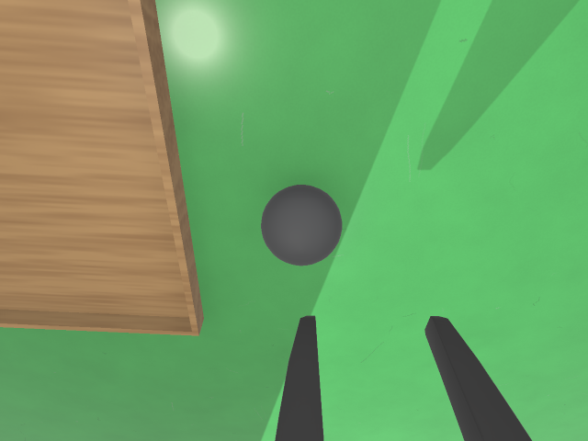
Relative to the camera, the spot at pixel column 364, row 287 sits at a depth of 8.4 in.
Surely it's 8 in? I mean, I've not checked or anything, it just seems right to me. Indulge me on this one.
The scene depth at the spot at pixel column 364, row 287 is 8.4 in.
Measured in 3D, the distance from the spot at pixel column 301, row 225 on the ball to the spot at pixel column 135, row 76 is 3.7 in.
